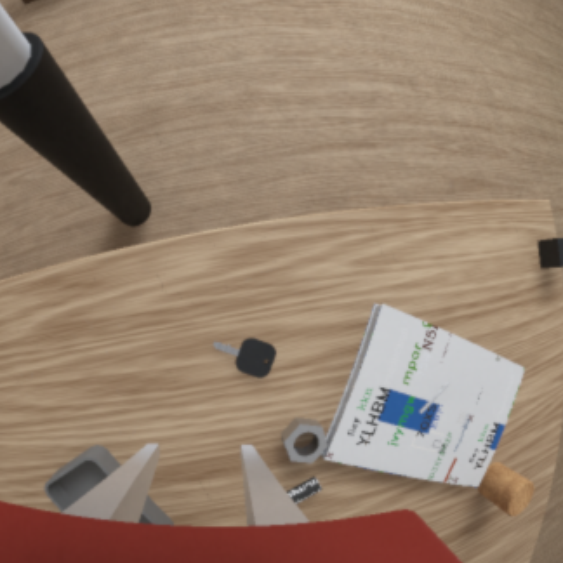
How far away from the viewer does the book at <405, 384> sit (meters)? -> 0.273 m
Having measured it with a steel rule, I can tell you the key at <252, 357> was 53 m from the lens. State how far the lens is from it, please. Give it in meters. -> It looks closer to 0.262 m, so I'd double-check that 53 m.
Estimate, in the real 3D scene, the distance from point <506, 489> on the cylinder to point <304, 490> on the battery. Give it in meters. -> 0.218 m
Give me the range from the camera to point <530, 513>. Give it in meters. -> 0.329 m
